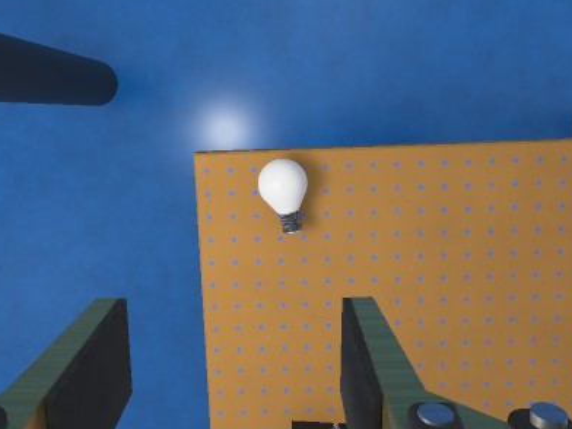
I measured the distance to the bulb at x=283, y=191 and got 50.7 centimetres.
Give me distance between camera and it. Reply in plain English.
Seen from the camera, the bulb at x=283, y=191 lies at a depth of 50.7 centimetres.
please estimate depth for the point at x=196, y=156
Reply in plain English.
The z-distance from the camera to the point at x=196, y=156 is 54.9 centimetres.
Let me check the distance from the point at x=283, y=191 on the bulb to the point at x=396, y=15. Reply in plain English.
In the real scene, the point at x=283, y=191 on the bulb and the point at x=396, y=15 are separated by 98 centimetres, point to point.
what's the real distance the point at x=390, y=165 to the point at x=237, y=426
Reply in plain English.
Straight-line distance, the point at x=390, y=165 to the point at x=237, y=426: 33.4 centimetres.
